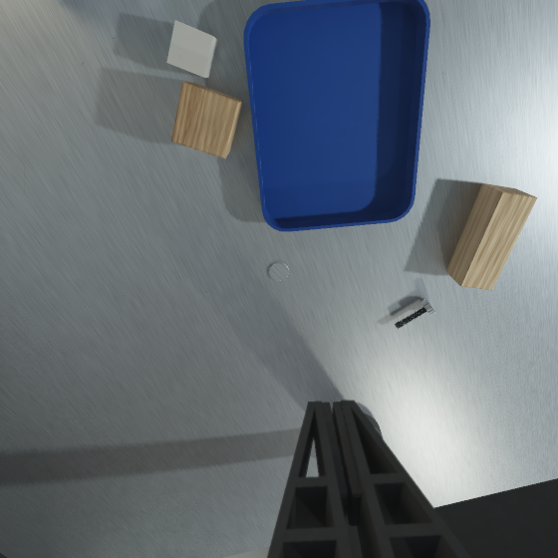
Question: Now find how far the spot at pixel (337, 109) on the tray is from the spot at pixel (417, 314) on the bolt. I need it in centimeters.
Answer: About 22.8 cm.

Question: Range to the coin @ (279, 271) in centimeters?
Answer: About 38.5 cm.

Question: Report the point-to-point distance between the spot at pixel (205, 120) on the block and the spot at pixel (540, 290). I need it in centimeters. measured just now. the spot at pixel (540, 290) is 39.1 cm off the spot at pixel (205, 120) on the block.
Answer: 39.1 cm.

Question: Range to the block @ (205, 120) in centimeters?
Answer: About 27.8 cm.

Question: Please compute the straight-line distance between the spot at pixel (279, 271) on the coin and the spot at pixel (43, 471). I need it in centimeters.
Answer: About 46.2 cm.

